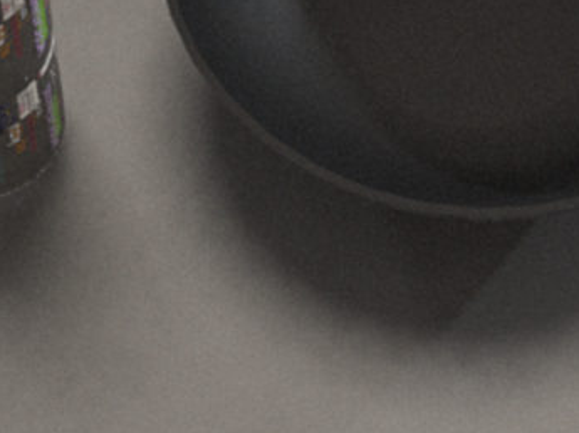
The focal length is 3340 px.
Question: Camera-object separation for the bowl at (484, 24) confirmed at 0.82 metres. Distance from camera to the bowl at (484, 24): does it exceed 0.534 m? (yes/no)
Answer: Yes.

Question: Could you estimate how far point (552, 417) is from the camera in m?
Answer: 0.777

